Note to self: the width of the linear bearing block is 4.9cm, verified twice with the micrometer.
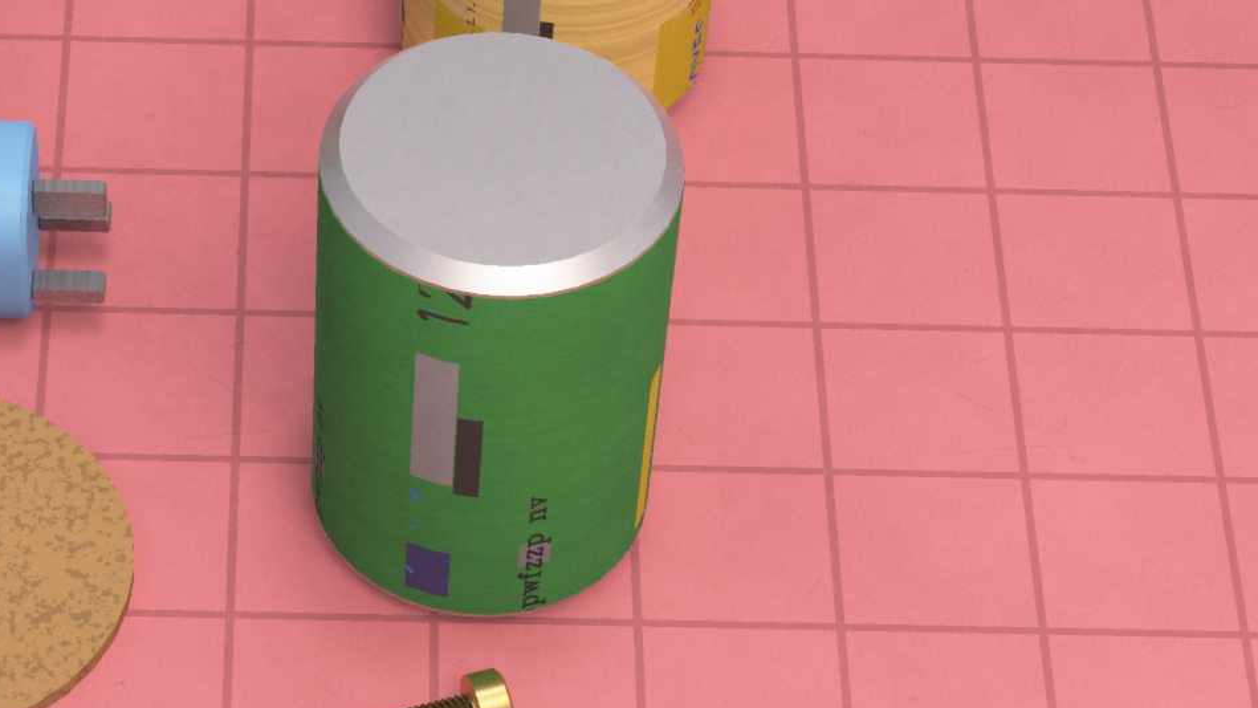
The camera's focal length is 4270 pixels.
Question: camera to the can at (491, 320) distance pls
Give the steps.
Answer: Actual size ~ 7.2 cm
Edges: (316, 319), (667, 330)
Apparent size = sqrt((667 - 316)**2 + (330 - 319)**2) = 351 px
Distance = focal length * actual size / apparent size = 4270 * 7.2 / 351 = 87.6 cm
